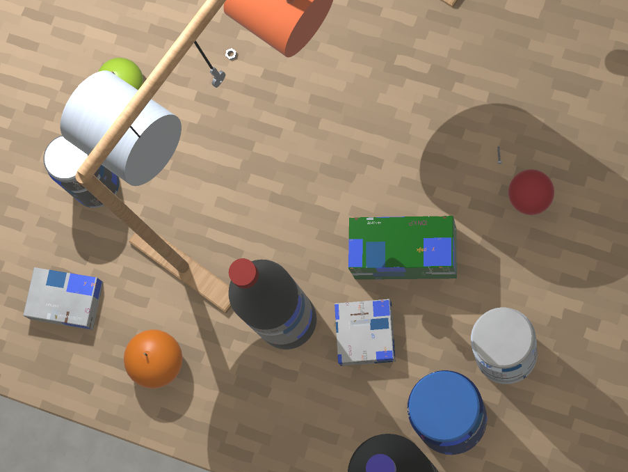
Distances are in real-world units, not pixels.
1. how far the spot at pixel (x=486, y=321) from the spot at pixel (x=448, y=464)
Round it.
around 0.2 meters
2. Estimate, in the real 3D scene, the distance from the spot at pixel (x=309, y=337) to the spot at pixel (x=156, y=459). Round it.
around 0.8 meters
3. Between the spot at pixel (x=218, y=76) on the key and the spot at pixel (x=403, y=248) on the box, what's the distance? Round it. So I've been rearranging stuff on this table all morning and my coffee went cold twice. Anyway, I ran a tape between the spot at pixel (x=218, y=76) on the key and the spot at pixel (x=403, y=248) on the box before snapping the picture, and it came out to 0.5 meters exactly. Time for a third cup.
0.5 meters
